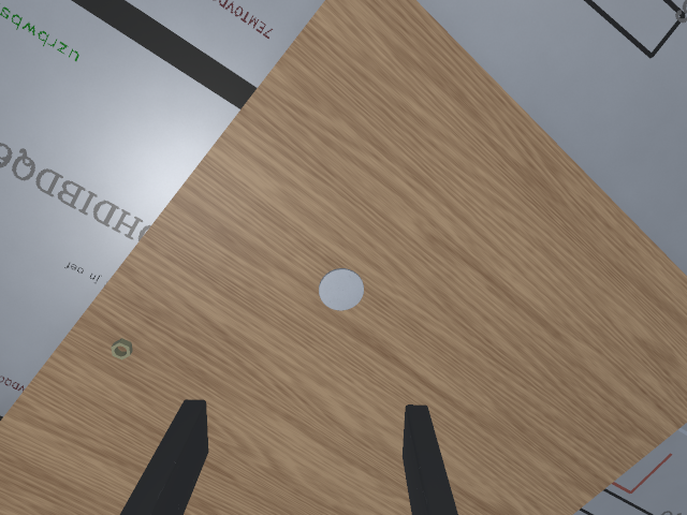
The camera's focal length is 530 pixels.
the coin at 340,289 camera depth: 295 mm.
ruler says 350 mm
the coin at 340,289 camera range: 350 mm.
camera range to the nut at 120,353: 355 mm.
